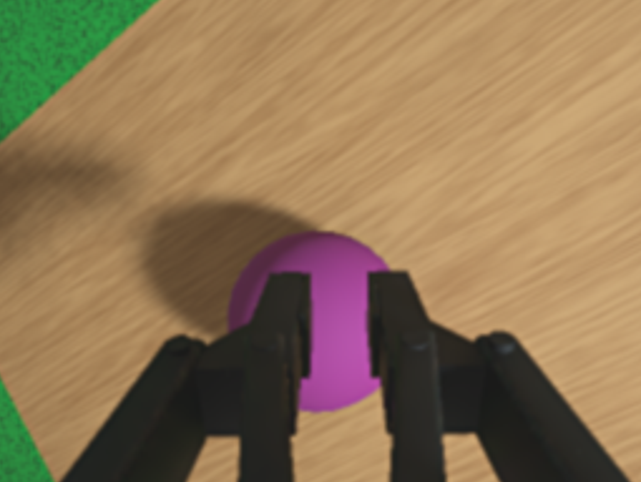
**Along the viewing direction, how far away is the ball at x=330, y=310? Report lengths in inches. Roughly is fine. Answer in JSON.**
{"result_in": 7}

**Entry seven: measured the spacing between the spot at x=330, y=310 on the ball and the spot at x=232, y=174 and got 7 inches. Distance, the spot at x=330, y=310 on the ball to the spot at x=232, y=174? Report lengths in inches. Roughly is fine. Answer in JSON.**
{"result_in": 7}

